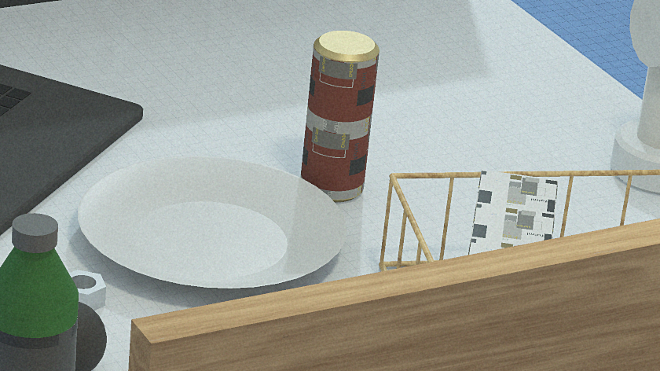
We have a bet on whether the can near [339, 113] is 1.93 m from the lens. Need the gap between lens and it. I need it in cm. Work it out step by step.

Actual span ≈ 5.3 cm
Edge pixels: (306, 112), (371, 119)
Span in pixels = √((371 − 306)² + (119 − 112)²) = 65 px
Focal length ≈ 2480 px
Depth = focal length × actual span / span in pixels = 2480 × 5.3 / 65 = 202.2 cm
